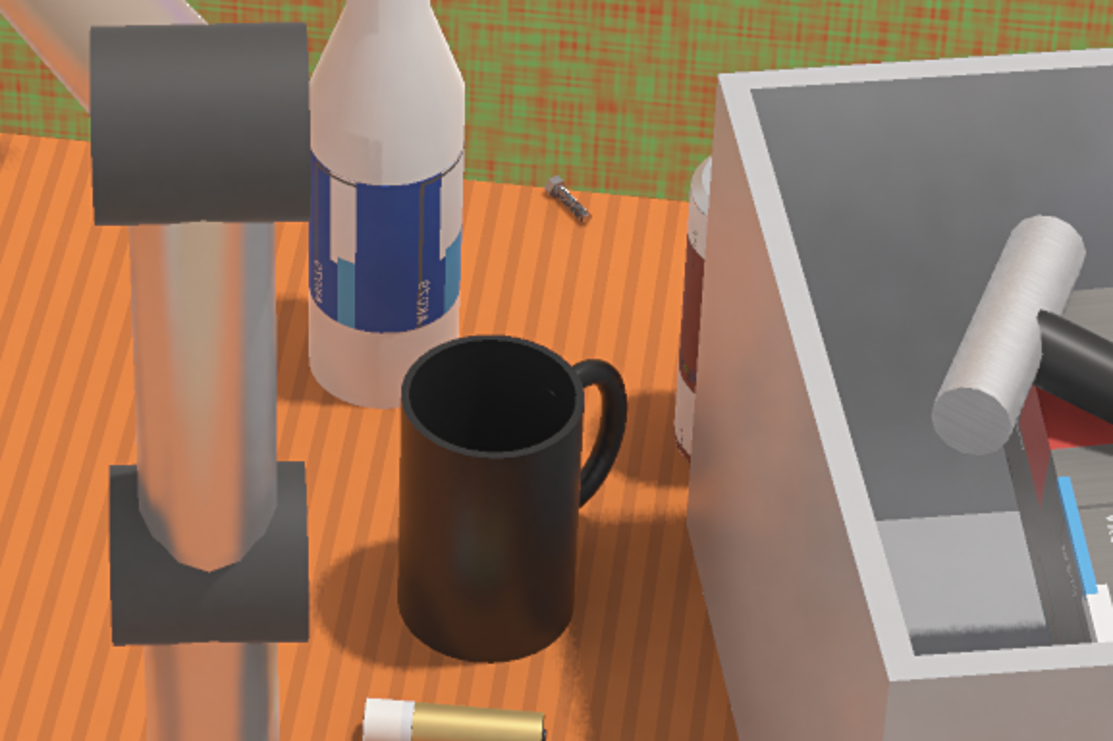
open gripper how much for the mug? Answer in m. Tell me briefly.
About 0.07 m.
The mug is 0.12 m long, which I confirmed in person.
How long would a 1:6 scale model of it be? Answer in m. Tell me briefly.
That would be 0.02 m.
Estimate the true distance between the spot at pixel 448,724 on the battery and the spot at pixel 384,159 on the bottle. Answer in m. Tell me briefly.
0.22 m
